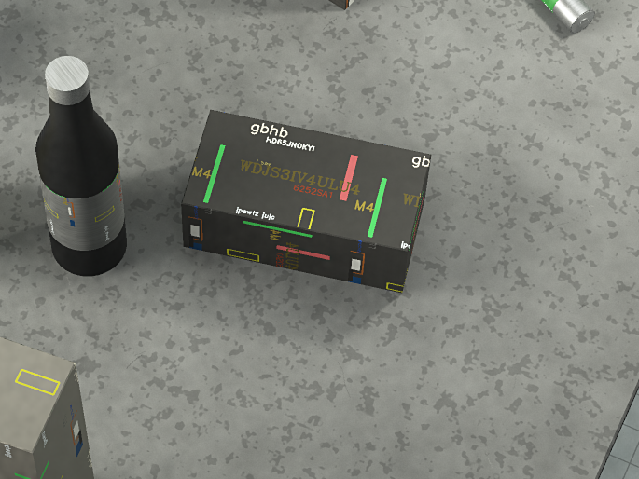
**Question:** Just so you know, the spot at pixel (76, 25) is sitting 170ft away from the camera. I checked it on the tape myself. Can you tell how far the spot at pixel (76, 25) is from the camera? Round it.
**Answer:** It looks closer to 6ft, so I'd double-check that 170ft.

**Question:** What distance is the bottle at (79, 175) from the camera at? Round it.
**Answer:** Depth: 5ft.

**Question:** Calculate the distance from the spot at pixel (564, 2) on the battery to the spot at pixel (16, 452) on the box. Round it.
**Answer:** Roughly 2ft.

